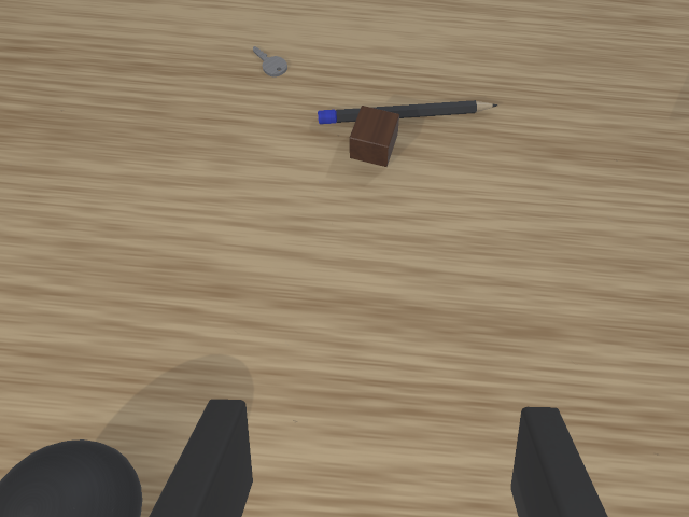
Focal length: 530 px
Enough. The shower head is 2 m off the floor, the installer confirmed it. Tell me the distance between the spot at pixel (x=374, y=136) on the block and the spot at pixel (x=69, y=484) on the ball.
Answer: about 0.271 m
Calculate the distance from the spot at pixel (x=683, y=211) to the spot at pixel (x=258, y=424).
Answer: about 0.331 m
